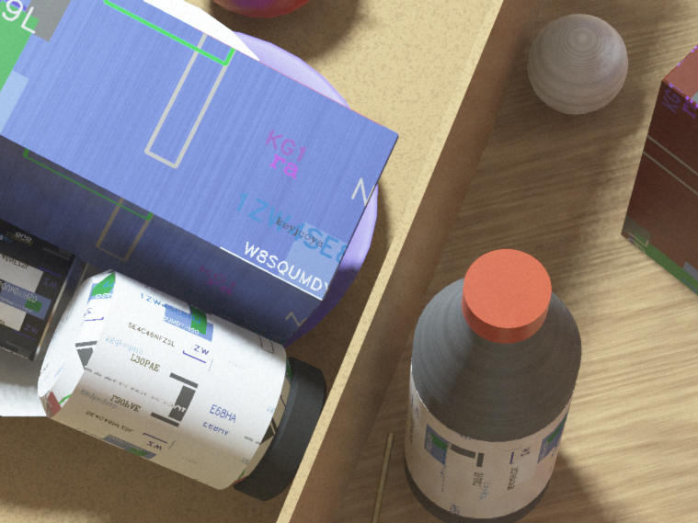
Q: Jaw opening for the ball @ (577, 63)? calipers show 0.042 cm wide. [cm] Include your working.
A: 0.042 cm can't be right, so I'll go by the picture.
Depth ~ 94.5 cm
Opposite edges: (538, 34), (617, 93)
Span in the image = sqrt((617 - 538)**2 + (93 - 34)**2) = 99 px
Focal length ~ 2220 px
Actual span = depth * span in the image / focal length = 94.5 * 99 / 2220 = 4.2 cm
